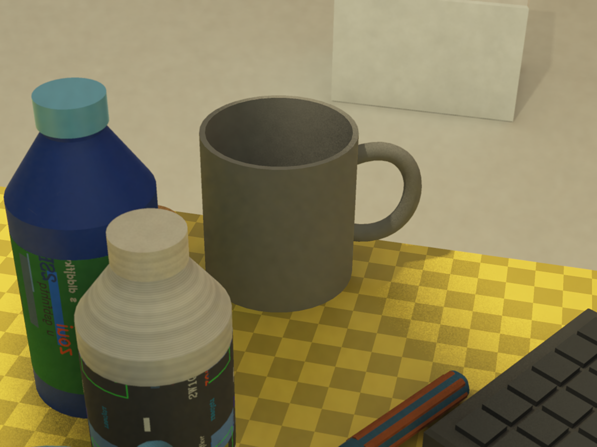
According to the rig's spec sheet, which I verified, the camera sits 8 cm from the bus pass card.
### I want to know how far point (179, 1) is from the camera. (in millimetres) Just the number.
2598

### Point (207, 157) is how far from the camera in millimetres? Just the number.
508

